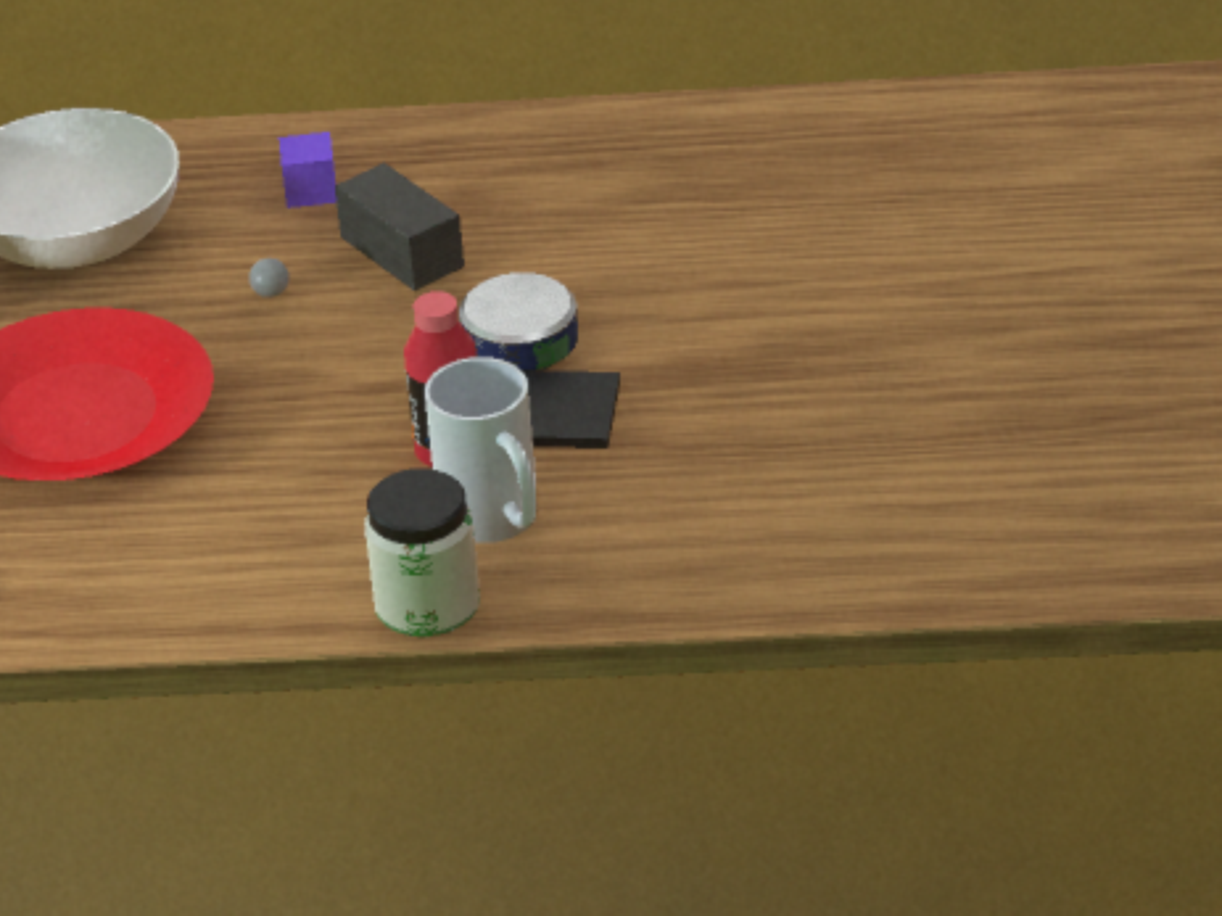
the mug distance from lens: 8 ft.
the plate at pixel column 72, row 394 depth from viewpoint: 9 ft.
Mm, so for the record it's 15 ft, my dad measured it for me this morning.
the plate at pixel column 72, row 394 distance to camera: 15 ft.
